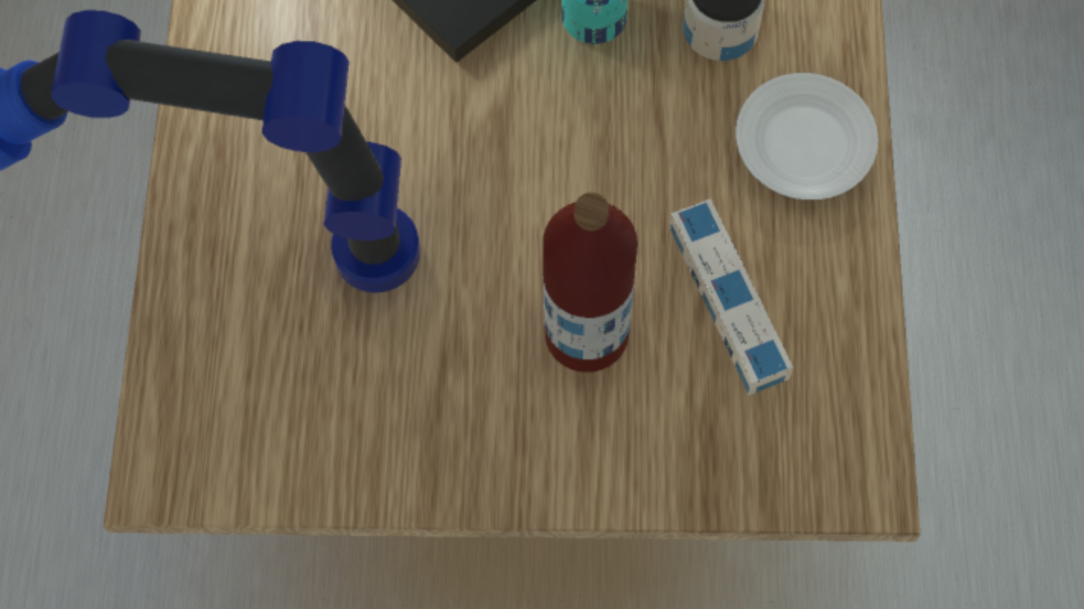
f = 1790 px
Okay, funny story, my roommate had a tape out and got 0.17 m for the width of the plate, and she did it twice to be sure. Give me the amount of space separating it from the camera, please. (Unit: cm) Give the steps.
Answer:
Physical size = 17.0 cm (from the question)
Opposite edges: (737, 136), (877, 136)
Size in the image = 877 - 737 = 140 px
Depth = focal length * physical size / size in the image = 1790 * 17.0 / 140 = 217.4 cm
